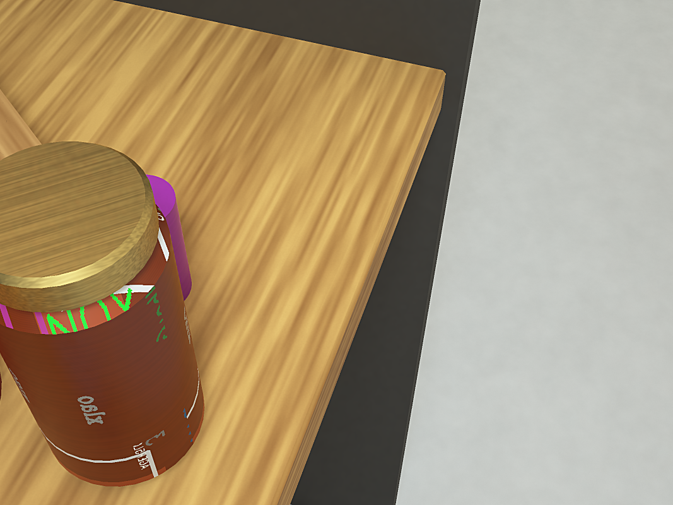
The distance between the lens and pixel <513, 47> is 158.9 cm.
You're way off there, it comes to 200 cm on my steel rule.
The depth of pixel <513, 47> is 200 cm.
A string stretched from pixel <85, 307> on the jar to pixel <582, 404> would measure 122.9 cm.
